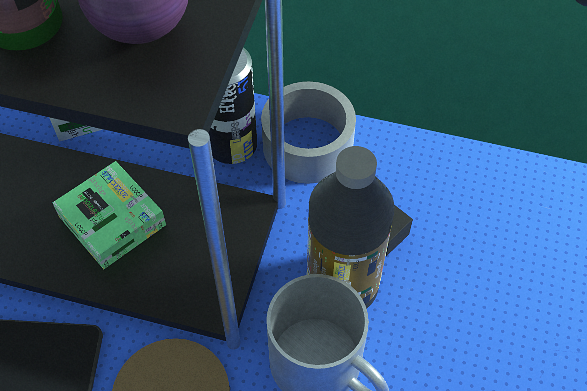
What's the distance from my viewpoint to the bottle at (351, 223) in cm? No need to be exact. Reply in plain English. The z-distance from the camera to the bottle at (351, 223) is 62 cm.
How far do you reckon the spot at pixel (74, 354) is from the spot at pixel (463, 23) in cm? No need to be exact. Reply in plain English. As the crow flies, the spot at pixel (74, 354) to the spot at pixel (463, 23) is 75 cm.
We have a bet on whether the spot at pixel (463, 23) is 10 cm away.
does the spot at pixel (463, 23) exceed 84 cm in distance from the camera yes
